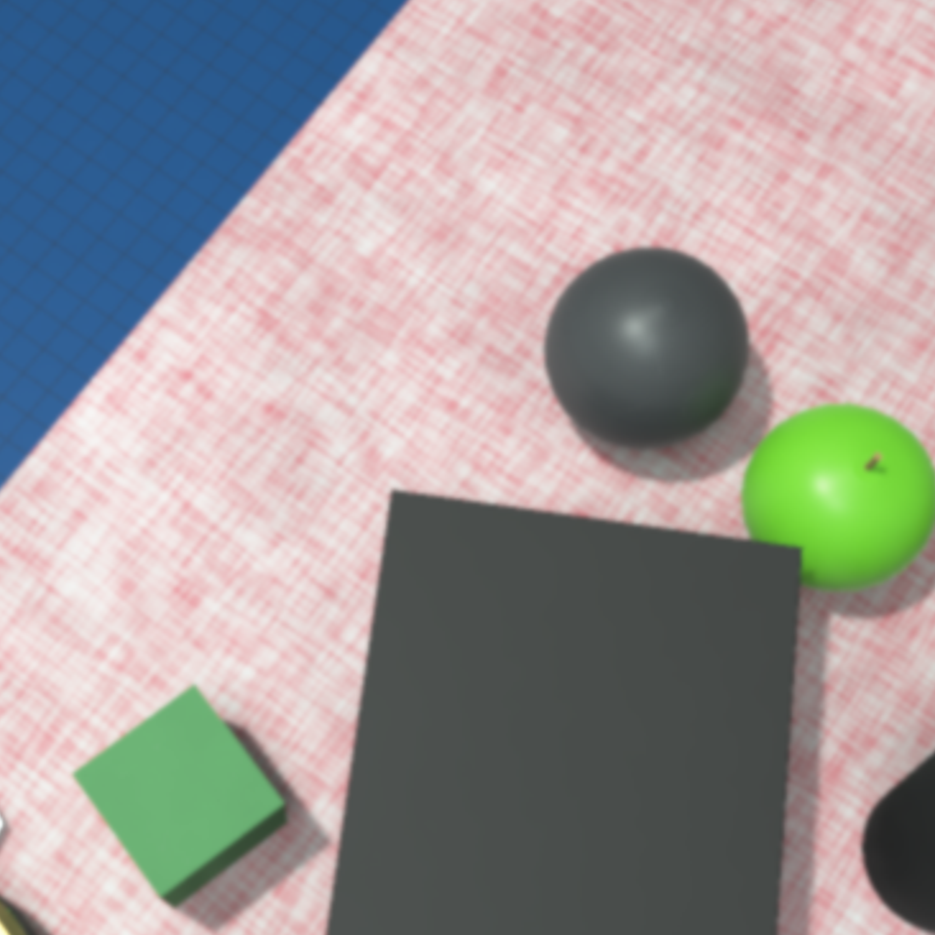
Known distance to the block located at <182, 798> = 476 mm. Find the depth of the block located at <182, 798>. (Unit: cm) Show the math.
Depth ≈ 47.6 cm (from the question)
So the depth is 47.6 cm.
